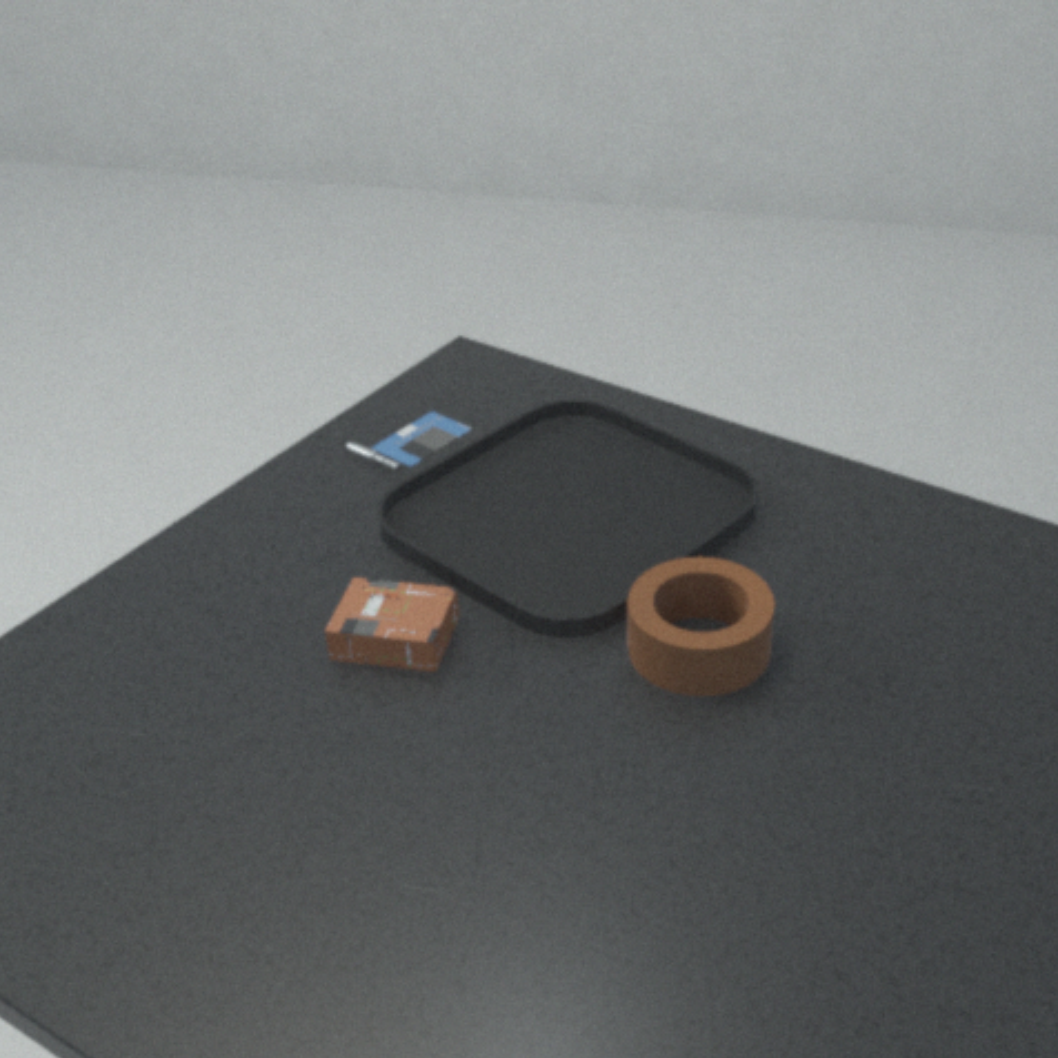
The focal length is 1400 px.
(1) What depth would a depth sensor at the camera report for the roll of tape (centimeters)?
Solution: 106.2 cm
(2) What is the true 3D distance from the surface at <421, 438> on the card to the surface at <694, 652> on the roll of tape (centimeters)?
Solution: 45.4 cm
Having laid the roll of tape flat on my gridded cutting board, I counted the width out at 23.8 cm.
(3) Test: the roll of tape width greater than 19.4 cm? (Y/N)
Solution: Y
